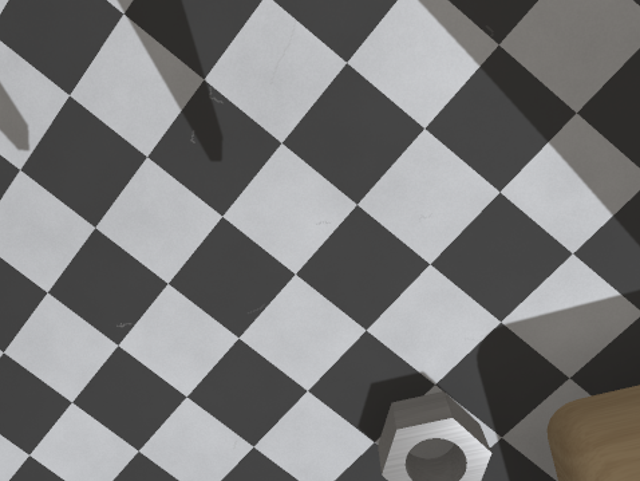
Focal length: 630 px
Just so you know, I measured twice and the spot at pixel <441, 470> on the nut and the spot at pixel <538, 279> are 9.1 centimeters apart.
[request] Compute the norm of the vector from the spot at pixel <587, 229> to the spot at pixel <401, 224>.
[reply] 7 centimeters.
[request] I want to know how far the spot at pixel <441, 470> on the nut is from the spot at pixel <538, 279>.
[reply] 9.1 centimeters.
